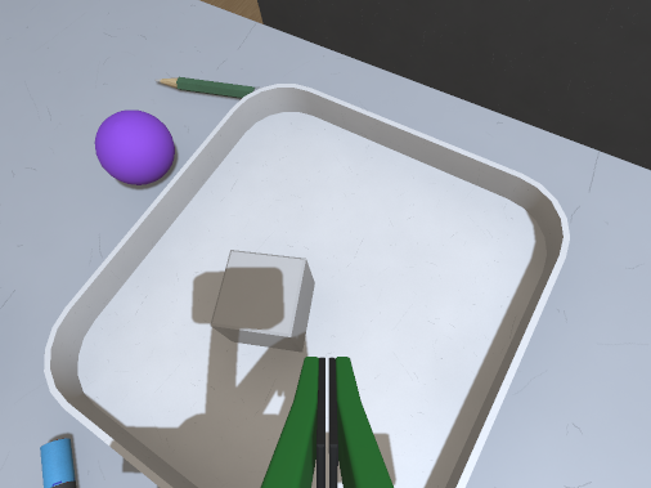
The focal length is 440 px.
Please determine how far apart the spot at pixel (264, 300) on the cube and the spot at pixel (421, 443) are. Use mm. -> The distance is about 109 mm.
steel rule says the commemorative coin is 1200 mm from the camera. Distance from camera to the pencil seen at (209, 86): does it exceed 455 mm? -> No.
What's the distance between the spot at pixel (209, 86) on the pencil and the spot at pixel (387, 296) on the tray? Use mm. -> About 210 mm.
